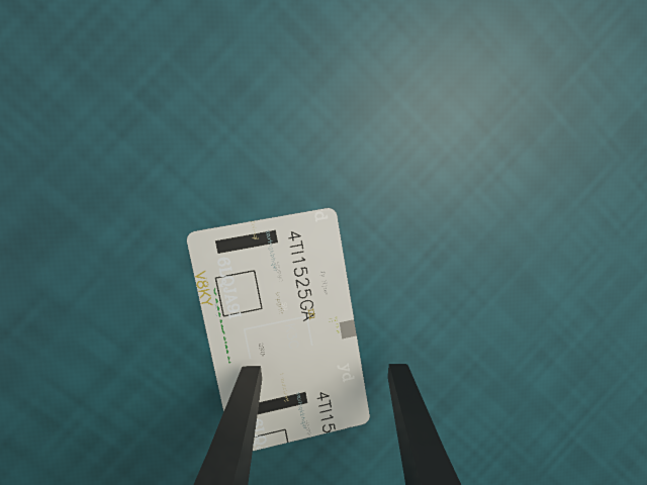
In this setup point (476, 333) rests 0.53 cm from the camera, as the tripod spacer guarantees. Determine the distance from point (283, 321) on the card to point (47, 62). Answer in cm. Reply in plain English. Looks like 12 cm.
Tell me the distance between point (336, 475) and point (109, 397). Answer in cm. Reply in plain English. 9 cm or so.
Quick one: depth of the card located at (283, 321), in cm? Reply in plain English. Roughly 15 cm from the viewpoint.
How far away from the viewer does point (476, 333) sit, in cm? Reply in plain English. Roughly 16 cm. The 0.53 cm figure must have the wrong number or unit.
